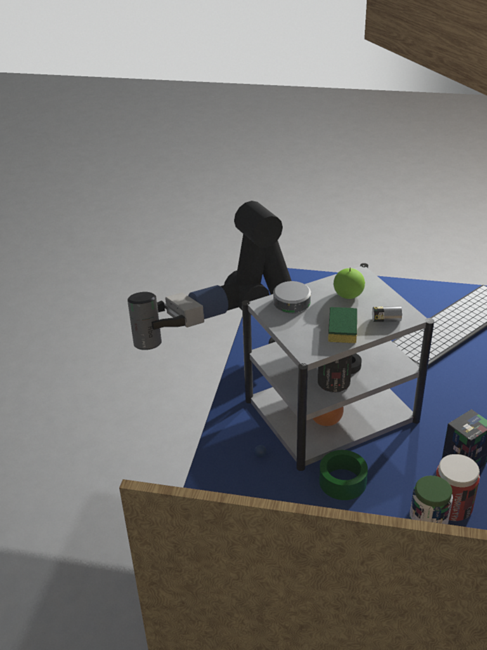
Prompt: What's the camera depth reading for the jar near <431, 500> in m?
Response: 1.58 metres

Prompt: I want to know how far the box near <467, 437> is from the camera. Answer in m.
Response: 1.72 metres

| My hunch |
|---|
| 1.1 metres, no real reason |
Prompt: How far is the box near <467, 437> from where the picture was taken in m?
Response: 1.72 metres

